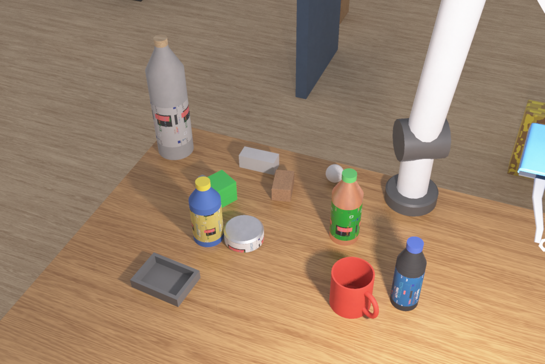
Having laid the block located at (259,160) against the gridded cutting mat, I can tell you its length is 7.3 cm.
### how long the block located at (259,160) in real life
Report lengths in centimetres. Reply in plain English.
7.3 cm end to end.

